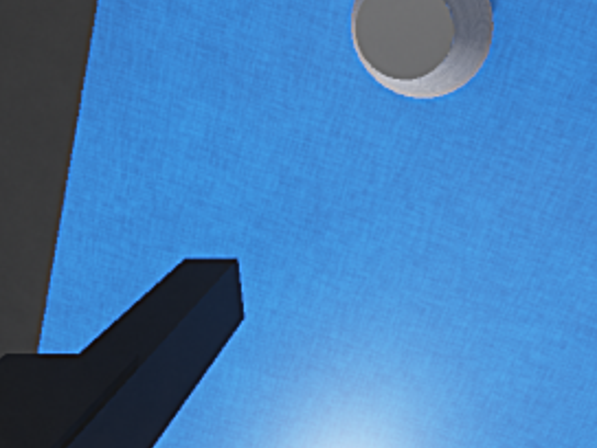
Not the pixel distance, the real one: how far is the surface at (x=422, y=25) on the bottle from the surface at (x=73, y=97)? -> around 144 cm
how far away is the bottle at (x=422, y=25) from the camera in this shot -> around 16.2 cm
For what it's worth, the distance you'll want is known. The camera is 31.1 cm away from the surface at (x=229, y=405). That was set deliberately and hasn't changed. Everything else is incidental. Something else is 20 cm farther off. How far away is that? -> 51.1 cm
